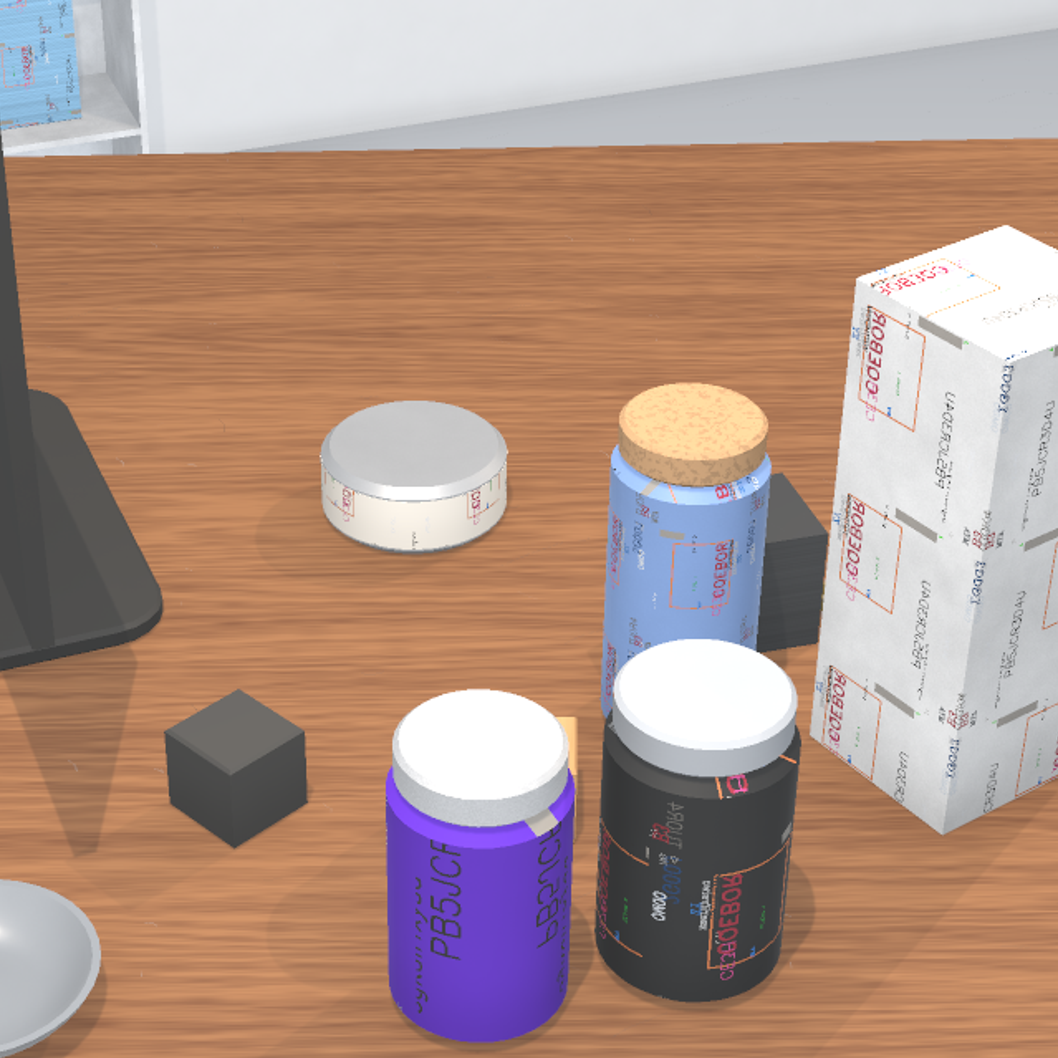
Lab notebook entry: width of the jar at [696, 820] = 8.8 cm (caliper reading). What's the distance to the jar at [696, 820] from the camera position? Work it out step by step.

Real size: about 8.8 cm, as given
Endpoints: (599, 816), (791, 824)
Size in the image = sqrt((791 - 599)^2 + (824 - 816)^2) = 192 px
Focal length: about 2440 px
Depth = focal length * real size / size in the image = 2440 * 8.8 / 192 = 111.8 cm
